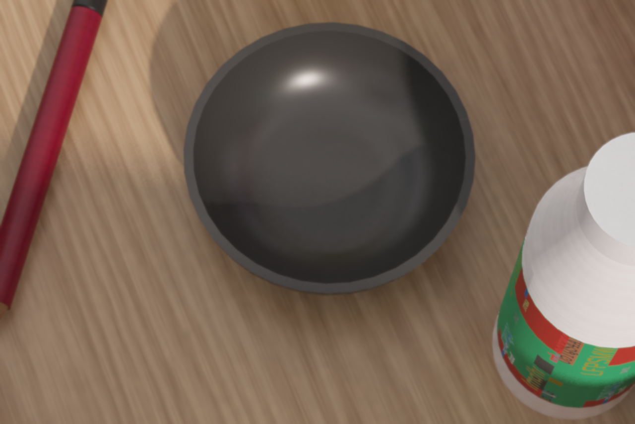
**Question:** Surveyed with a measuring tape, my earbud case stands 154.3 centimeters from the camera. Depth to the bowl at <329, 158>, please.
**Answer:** 55.9 centimeters

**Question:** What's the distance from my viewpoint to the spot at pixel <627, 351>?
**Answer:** 46.3 centimeters

